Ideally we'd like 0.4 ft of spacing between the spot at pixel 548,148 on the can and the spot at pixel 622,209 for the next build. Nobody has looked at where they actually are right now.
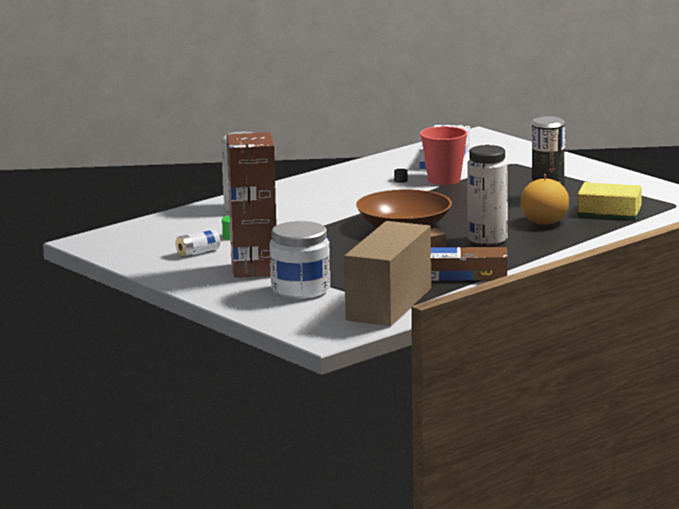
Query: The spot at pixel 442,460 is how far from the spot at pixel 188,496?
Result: 6.7 ft.
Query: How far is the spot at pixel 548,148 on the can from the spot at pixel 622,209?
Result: 0.5 ft.
